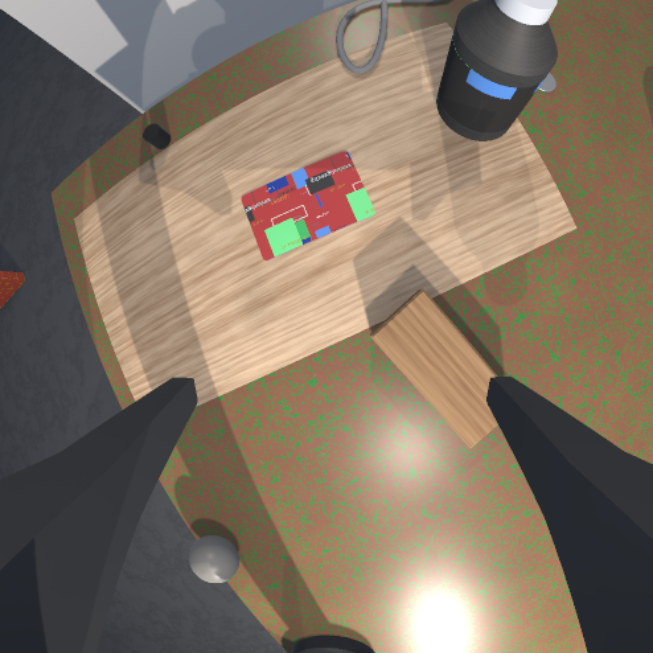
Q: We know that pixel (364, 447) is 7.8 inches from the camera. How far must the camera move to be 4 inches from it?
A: 3.8 inches
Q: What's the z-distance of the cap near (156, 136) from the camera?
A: roughly 7.5 inches
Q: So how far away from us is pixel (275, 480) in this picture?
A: roughly 8.1 inches
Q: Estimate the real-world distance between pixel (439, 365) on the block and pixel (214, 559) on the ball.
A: roughly 6.8 inches
